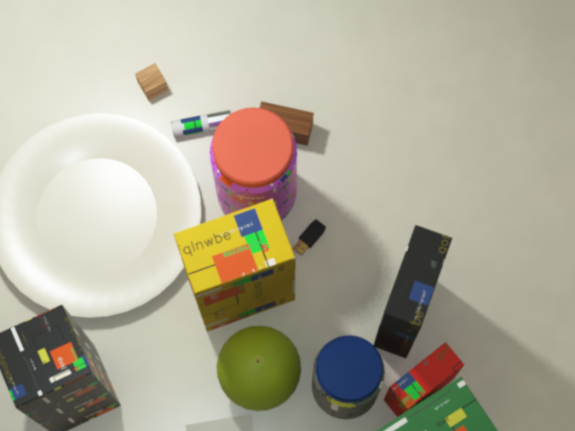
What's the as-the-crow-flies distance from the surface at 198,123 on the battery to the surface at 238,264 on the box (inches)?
~10 in
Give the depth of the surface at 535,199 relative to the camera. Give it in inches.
~53.9 in
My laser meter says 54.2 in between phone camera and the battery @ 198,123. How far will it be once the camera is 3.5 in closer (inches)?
50.7 in
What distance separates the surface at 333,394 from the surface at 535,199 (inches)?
~13 in
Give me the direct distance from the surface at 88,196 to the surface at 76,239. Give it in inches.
~1.9 in
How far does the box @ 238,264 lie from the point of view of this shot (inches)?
~46.1 in
